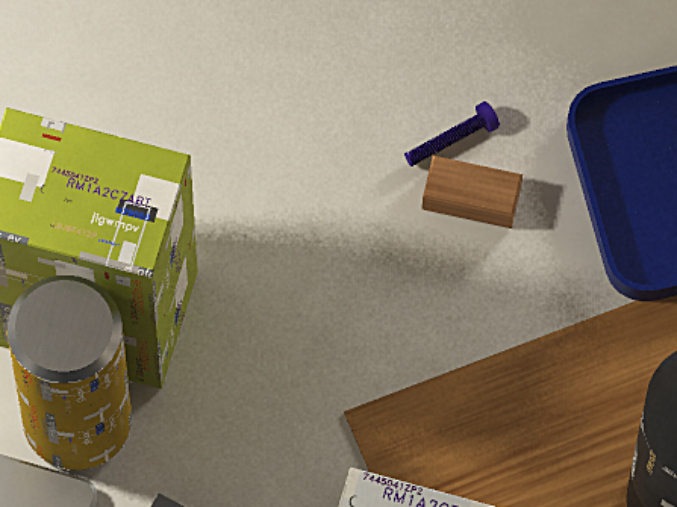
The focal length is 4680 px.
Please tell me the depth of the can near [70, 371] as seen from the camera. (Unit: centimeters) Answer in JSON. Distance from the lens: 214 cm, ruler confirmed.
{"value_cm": 214}
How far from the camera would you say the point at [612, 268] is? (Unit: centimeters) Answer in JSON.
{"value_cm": 229}
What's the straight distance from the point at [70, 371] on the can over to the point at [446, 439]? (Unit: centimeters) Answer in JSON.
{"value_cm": 22}
